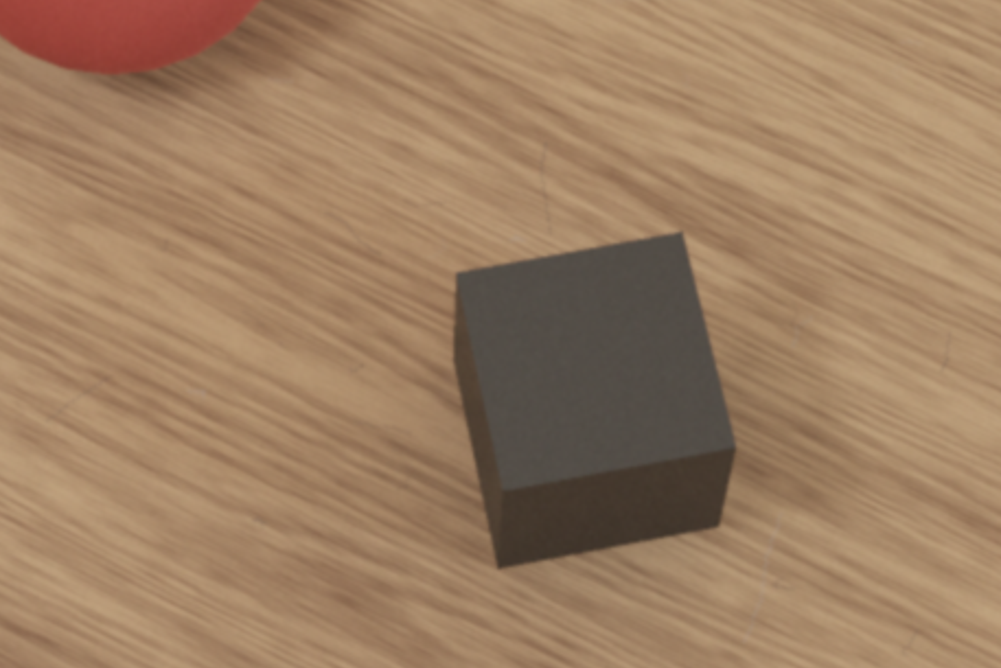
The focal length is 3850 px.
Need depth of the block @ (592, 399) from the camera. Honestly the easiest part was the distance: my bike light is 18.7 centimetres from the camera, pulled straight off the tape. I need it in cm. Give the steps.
Actual span ≈ 4.9 cm
Opposite edges: (467, 422), (716, 375)
Apparent span = √((716 - 467)² + (422 - 375)²) = 253 px
Depth = focal length · actual span / apparent span = 3850 · 4.9 / 253 = 74.6 cm
